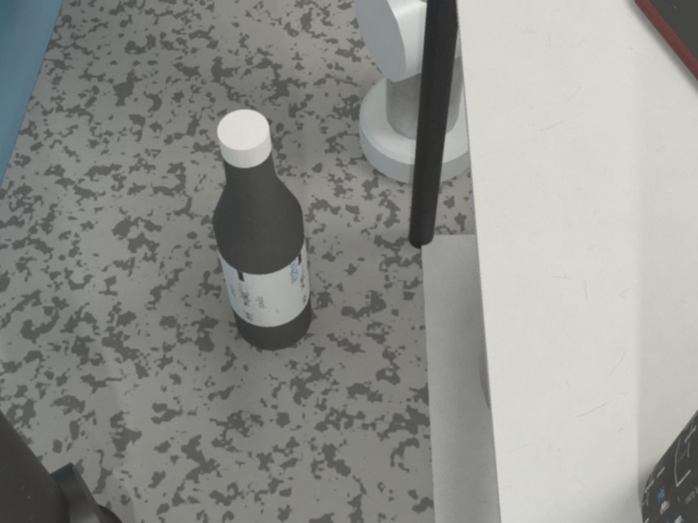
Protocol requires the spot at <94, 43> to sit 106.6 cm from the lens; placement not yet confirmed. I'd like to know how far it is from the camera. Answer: approximately 91.7 cm
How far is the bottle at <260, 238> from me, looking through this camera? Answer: approximately 62.2 cm
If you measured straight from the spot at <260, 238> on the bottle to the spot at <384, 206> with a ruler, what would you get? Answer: approximately 21.6 cm
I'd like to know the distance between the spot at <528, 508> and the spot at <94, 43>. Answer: approximately 69.9 cm
